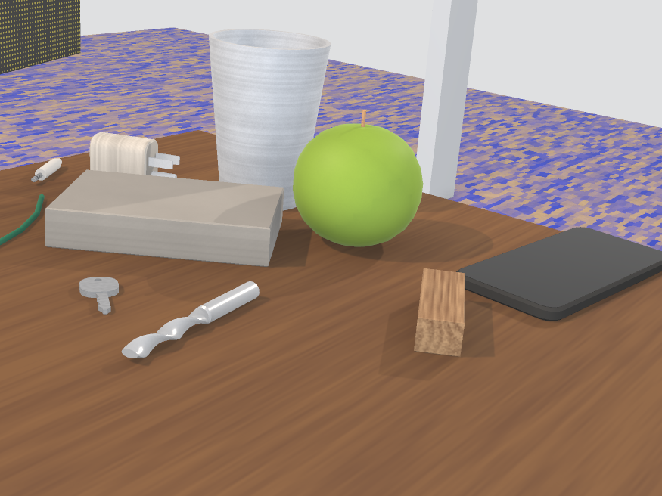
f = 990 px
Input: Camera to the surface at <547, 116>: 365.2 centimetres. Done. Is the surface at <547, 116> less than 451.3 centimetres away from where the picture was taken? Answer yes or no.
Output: yes
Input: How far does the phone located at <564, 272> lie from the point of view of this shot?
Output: approximately 43.9 centimetres
